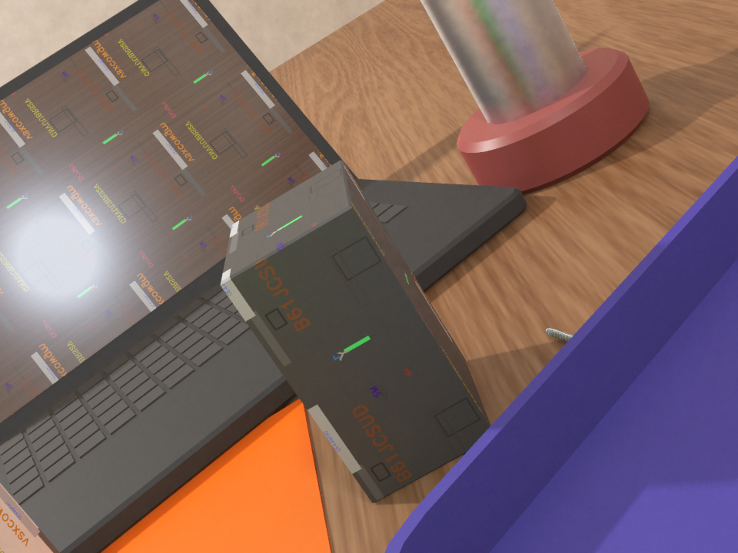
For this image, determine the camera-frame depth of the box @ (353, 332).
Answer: 33.3 centimetres
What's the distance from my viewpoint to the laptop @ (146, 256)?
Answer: 65.7 centimetres
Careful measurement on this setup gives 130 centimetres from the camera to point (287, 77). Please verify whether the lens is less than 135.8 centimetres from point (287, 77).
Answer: Yes
